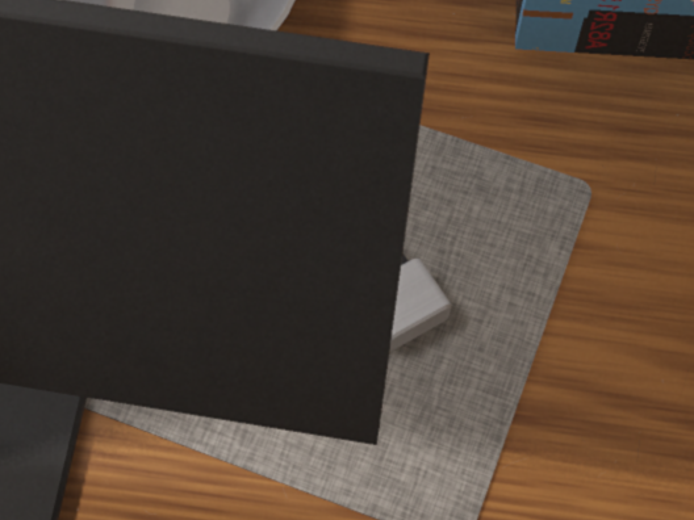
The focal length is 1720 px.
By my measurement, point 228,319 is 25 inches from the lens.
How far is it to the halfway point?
12.5 inches
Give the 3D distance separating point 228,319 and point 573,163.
about 13.4 inches
